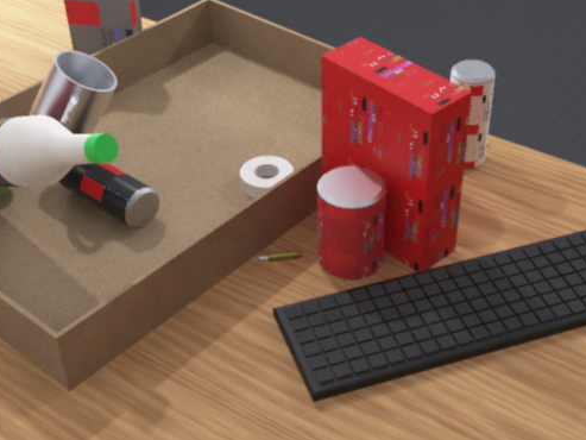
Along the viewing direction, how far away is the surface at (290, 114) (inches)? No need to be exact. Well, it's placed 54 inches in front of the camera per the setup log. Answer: 54 inches.
